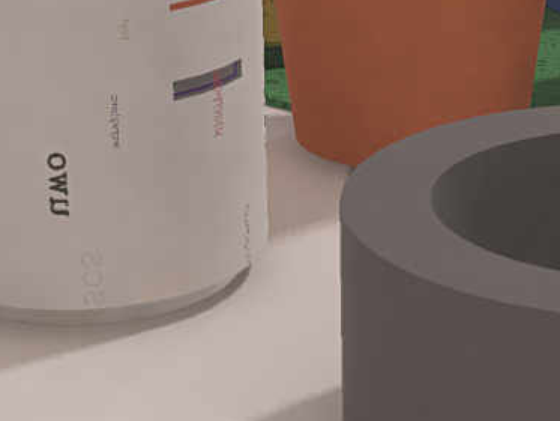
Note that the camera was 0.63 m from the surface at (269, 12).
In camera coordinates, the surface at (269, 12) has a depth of 0.63 m.
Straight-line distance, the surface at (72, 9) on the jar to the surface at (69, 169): 0.03 m.
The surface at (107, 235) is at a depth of 0.47 m.
